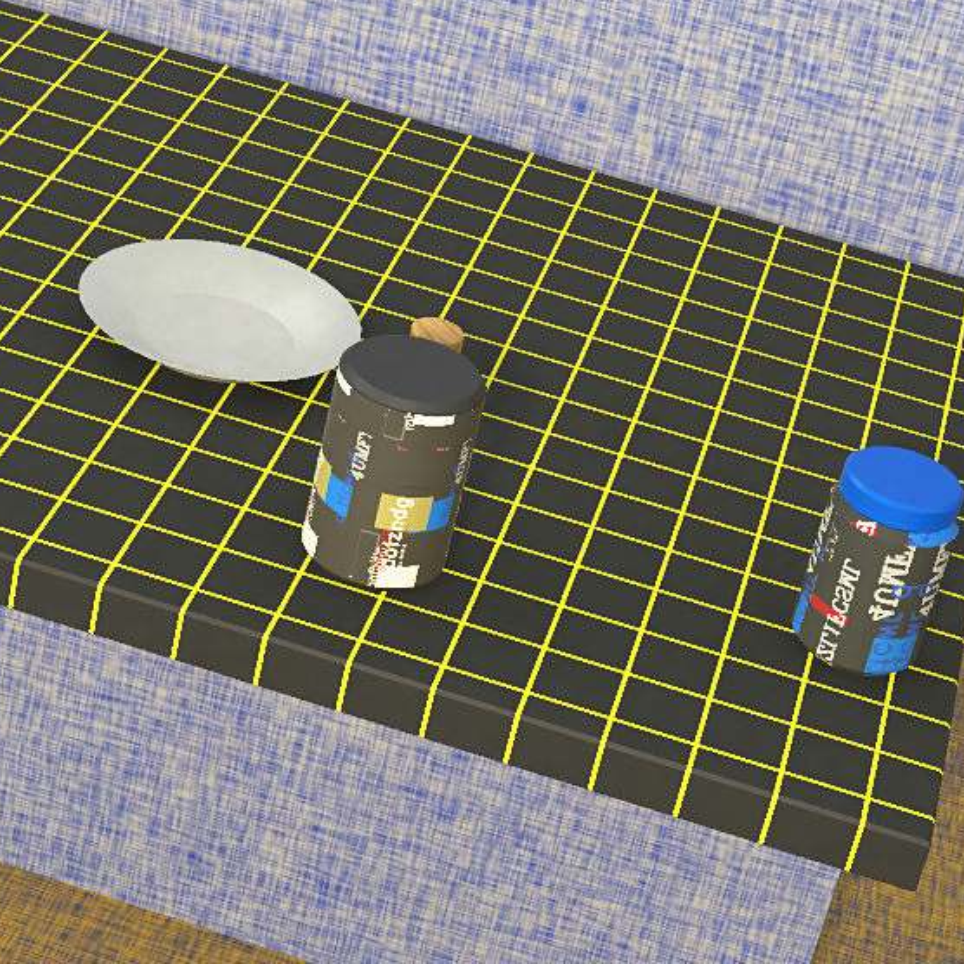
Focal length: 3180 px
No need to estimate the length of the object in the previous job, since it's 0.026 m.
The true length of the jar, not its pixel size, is 0.11 m.
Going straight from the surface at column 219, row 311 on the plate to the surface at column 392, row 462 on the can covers 0.28 m.
